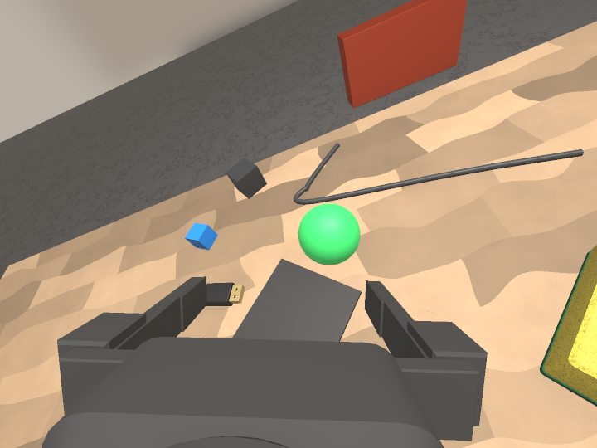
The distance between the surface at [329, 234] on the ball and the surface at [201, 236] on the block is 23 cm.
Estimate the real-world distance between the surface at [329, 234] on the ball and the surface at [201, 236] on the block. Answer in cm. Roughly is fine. 23 cm.
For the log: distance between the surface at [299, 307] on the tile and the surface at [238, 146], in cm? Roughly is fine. 242 cm.
